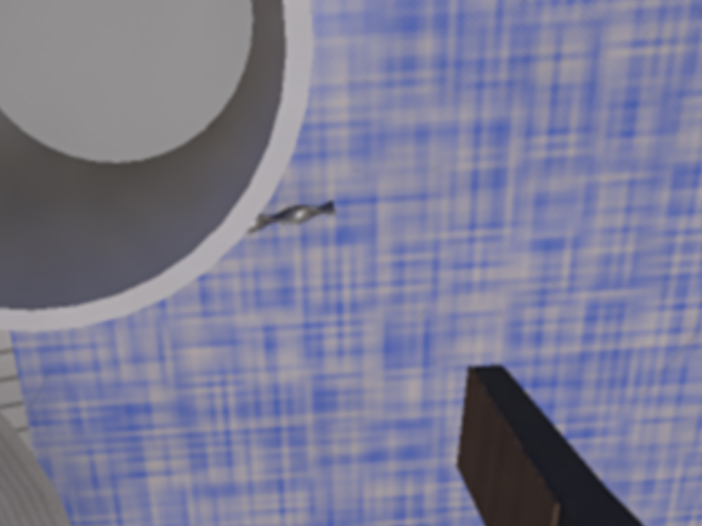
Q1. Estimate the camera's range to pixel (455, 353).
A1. 18.8 cm

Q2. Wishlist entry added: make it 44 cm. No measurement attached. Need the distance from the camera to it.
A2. 18.8 cm

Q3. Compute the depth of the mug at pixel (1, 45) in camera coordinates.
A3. 13.1 cm

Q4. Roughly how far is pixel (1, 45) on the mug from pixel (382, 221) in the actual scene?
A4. 9.8 cm

